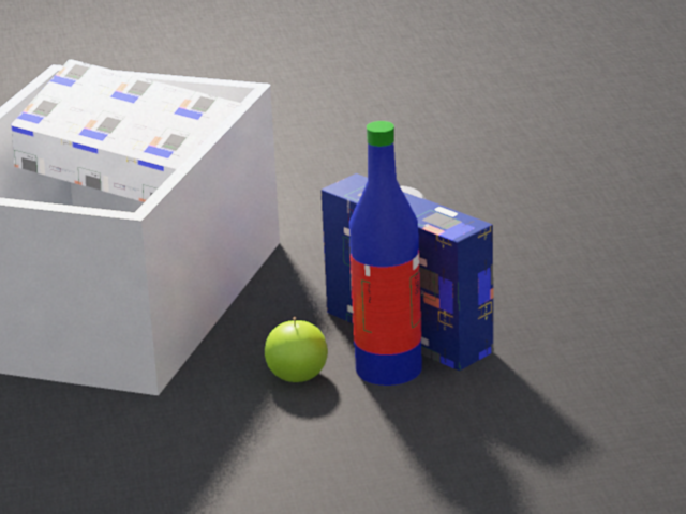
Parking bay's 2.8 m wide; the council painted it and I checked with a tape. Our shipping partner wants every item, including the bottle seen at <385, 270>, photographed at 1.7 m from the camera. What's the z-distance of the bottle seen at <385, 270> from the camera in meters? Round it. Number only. 2.2
